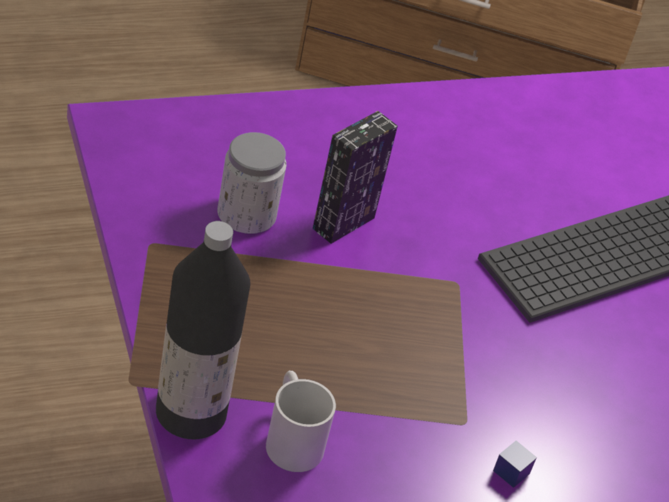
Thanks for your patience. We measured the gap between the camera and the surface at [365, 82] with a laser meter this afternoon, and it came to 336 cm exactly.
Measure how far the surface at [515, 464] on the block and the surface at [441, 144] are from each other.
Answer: 54 cm.
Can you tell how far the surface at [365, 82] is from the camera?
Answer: 336 cm.
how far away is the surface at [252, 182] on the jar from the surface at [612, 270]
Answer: 46 cm.
